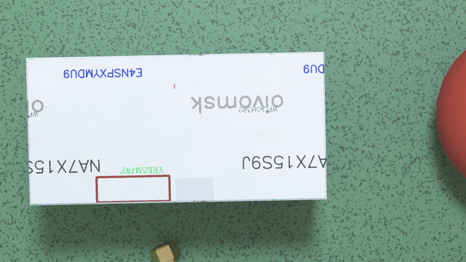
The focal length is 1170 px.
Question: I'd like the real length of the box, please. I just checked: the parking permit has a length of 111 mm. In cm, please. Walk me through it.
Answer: Depth ≈ 52.1 cm
Opposite edges: (27, 131), (325, 125)
Span in the image = sqrt((325 - 27)^2 + (131 - 125)^2) = 298 px
True span = depth * span in the image / focal length = 52.1 * 298 / 1170 = 13.3 cm
